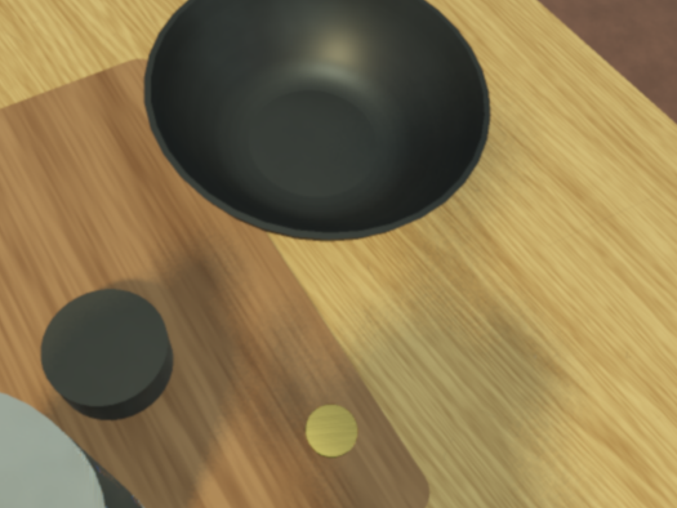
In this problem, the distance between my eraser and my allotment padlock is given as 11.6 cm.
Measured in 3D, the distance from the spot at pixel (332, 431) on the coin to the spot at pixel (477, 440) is 6.5 cm.
